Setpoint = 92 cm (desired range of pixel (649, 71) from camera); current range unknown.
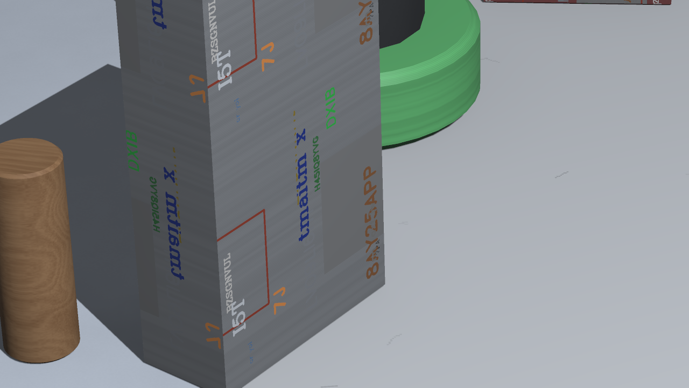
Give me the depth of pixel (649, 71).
114.3 cm

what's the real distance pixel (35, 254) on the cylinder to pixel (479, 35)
24.9 cm

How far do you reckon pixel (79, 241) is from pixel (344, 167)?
13.1 cm

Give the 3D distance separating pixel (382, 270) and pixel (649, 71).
20 cm

